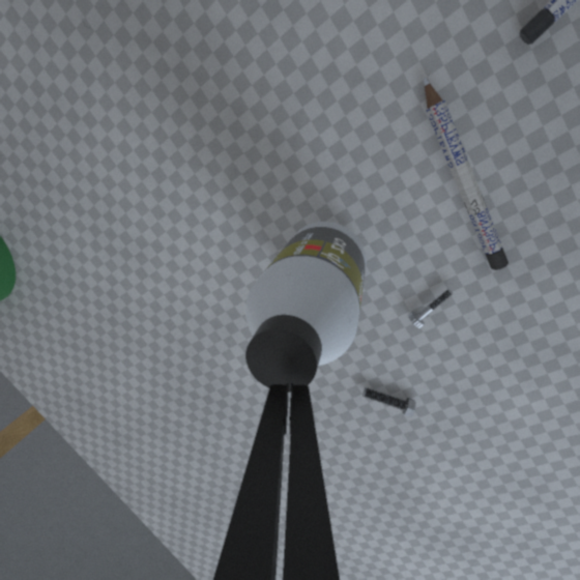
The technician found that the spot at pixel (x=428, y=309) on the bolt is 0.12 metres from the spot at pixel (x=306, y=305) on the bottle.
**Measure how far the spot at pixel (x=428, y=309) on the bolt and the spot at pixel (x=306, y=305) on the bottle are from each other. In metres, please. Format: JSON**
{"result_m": 0.12}

